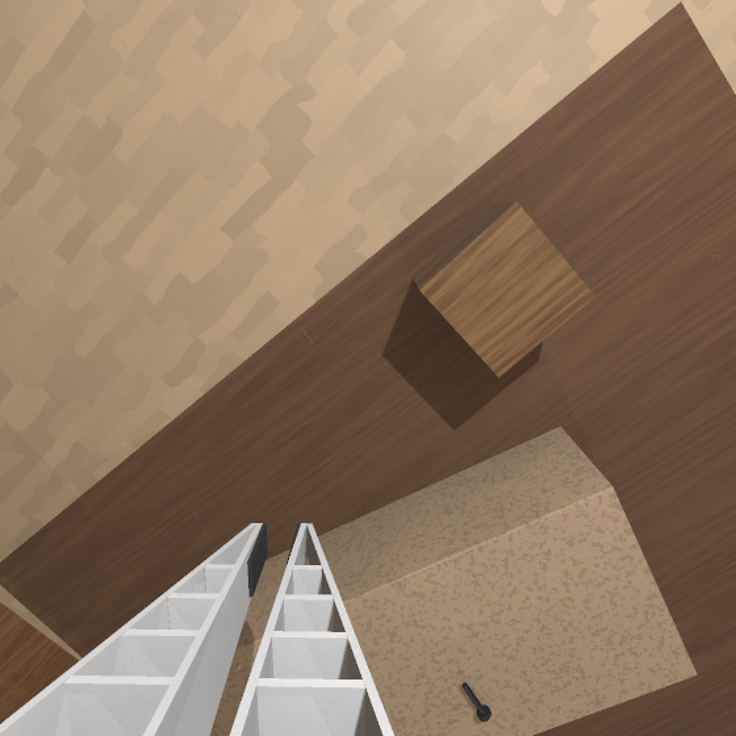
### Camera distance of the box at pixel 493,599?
The box at pixel 493,599 sits 256mm from the camera.

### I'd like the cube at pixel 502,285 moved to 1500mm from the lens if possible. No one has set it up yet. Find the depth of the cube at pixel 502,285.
The cube at pixel 502,285 is at a depth of 235mm.

